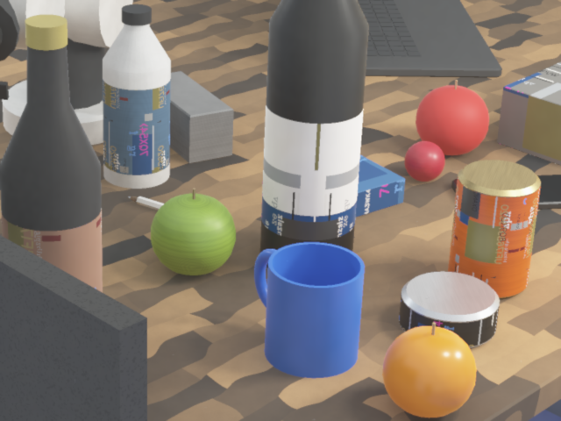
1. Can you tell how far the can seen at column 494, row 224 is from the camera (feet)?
4.3 ft
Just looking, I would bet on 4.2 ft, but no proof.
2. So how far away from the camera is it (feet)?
4.3 ft
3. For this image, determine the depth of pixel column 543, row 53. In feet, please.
6.4 ft
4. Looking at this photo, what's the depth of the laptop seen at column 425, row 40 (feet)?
6.4 ft
